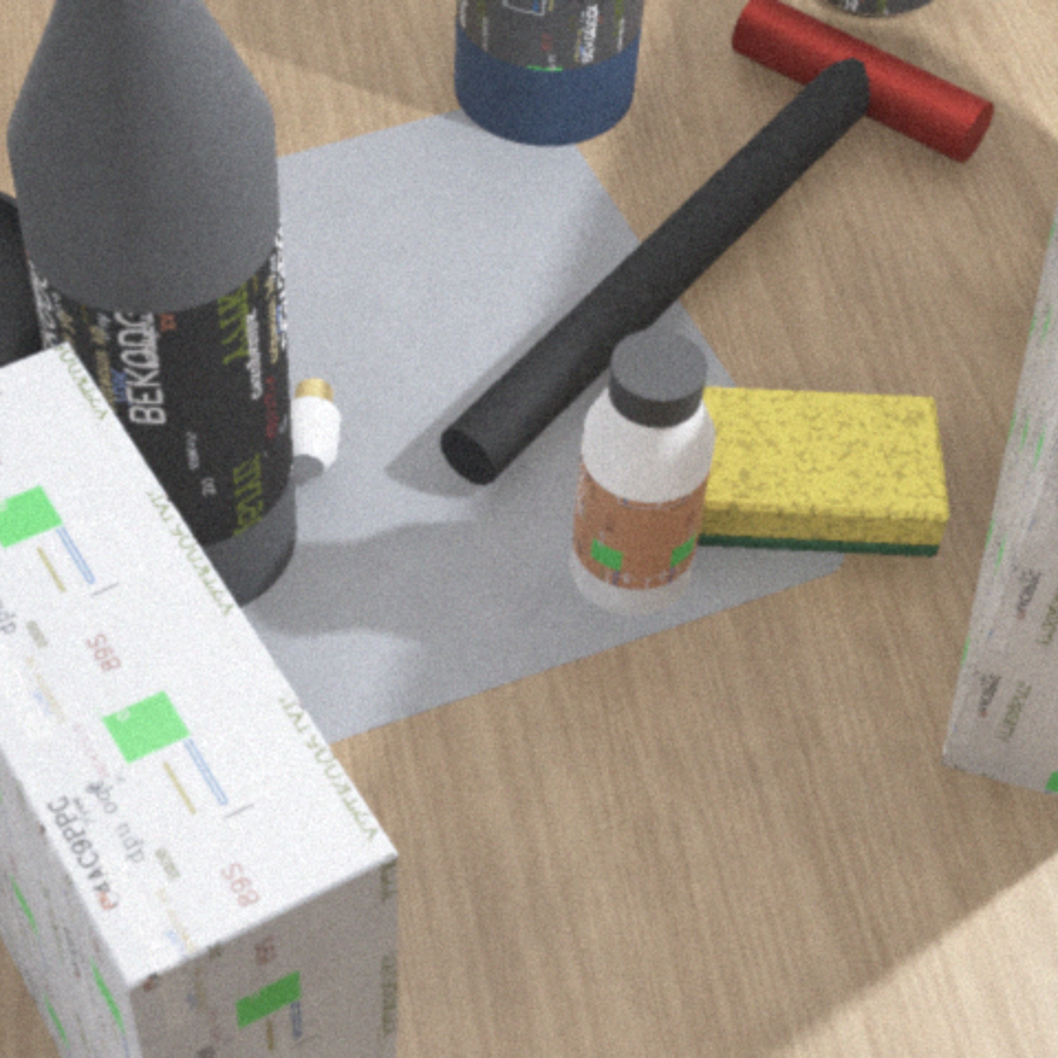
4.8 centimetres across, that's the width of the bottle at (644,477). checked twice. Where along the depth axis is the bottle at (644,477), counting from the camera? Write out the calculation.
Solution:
Real span ≈ 4.8 cm (your figure)
Edge pixels: (581, 463), (705, 481)
Span in the image = sqrt((705 - 581)^2 + (481 - 463)^2) = 125 px
Focal length ≈ 2170 px
Depth = focal length * real span / span in the image = 2170 * 4.8 / 125 = 83.3 cm
